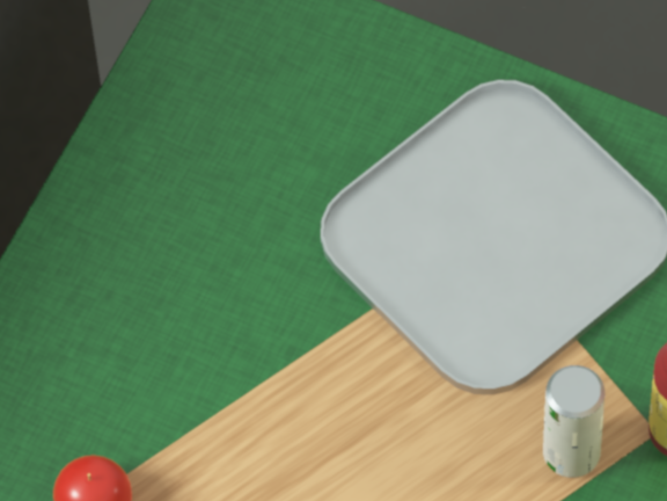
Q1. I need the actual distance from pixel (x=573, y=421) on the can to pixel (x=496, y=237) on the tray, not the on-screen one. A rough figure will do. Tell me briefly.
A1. I'd say 0.3 m.

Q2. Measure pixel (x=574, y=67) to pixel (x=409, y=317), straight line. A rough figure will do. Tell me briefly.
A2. Just about 1.2 m.

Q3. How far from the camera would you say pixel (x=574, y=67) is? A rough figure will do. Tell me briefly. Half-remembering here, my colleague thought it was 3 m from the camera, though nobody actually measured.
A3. It's 5 m away.

